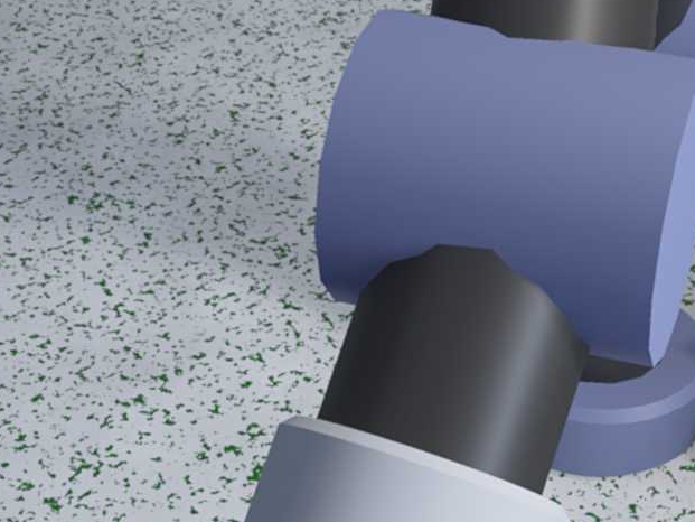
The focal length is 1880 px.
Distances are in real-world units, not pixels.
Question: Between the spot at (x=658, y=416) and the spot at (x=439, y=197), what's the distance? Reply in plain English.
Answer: Approximately 34.2 centimeters.

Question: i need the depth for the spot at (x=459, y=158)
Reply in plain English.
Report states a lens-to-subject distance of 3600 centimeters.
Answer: About 41.6 centimeters, going by the photo. Is 3600 centimeters a typo?

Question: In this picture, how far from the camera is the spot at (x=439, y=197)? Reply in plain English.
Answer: The spot at (x=439, y=197) sits about 41.7 centimeters away.

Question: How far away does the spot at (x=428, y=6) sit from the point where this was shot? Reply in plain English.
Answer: About 108.6 centimeters.

